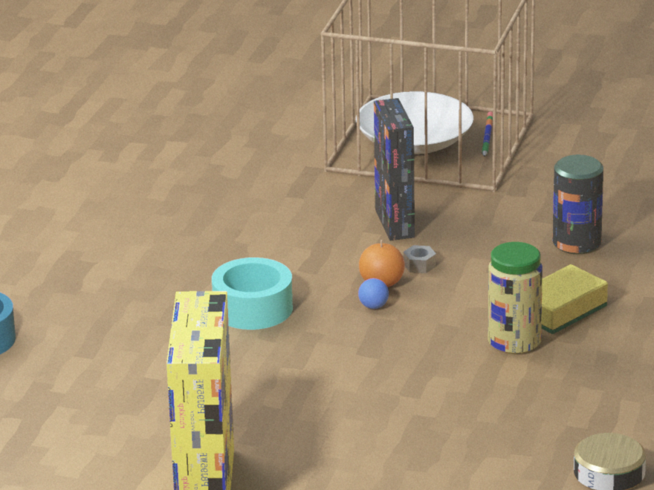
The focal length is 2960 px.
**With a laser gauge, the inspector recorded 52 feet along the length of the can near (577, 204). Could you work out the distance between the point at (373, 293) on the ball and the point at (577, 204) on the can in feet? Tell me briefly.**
Estimated: 1 foot.

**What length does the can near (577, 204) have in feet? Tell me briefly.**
52 feet can't be right. It looks like about 0.4 feet.

